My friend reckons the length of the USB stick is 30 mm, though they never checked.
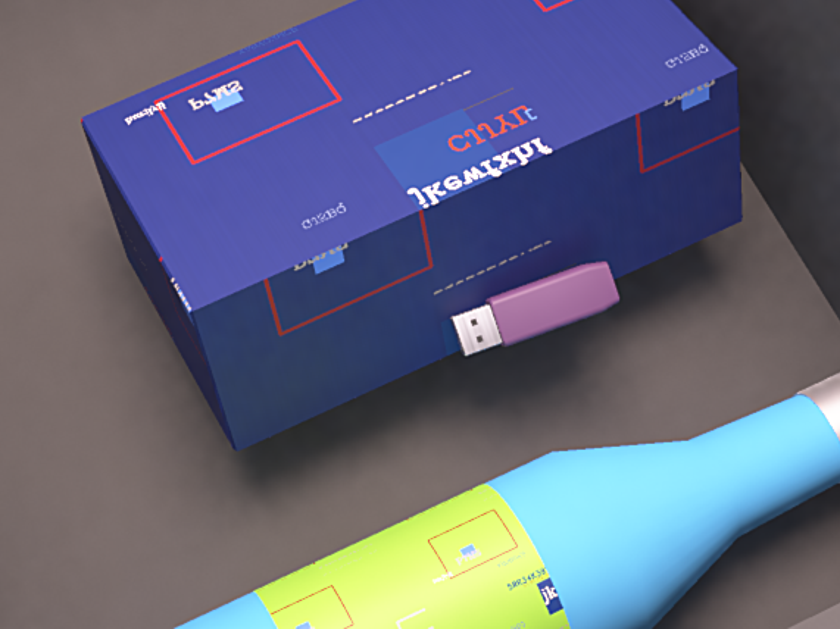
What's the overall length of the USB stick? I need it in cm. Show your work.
Depth ≈ 62.5 cm
Opposite edges: (456, 337), (612, 281)
Size in pixels = √((612 − 456)² + (337 − 281)²) = 166 px
Focal length ≈ 2110 px
True size = depth × size in pixels ÷ focal length = 62.5 × 166 ÷ 2110 = 4.9 cm
